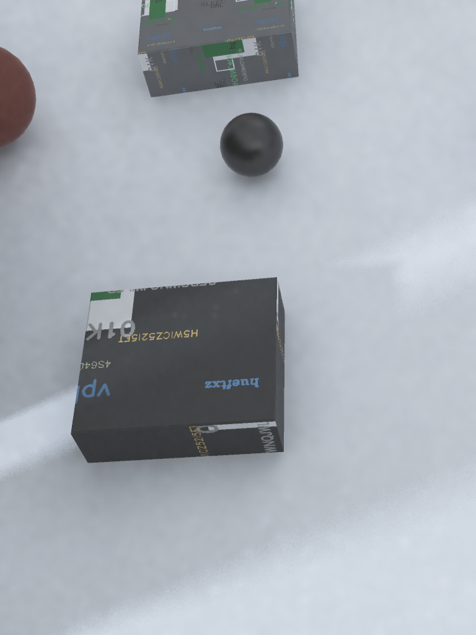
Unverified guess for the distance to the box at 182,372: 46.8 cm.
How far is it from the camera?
43.6 cm
